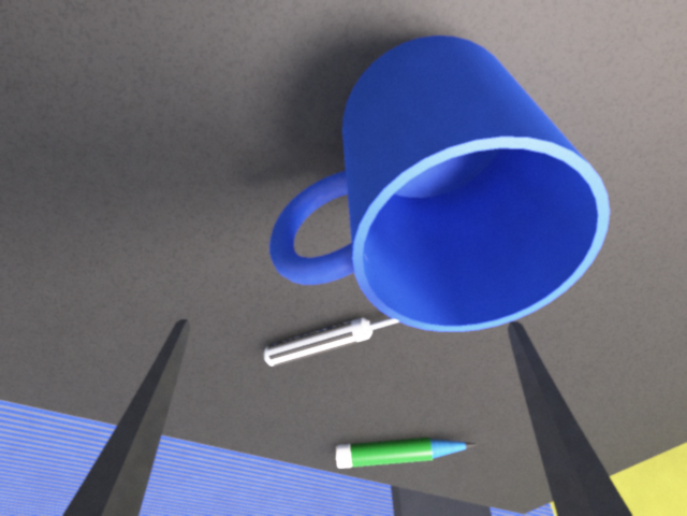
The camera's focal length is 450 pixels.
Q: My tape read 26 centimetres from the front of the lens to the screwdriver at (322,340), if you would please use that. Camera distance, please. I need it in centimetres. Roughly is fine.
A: 26
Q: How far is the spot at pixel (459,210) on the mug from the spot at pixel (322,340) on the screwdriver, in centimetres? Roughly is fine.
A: 12
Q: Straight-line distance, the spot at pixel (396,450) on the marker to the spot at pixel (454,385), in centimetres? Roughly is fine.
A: 8
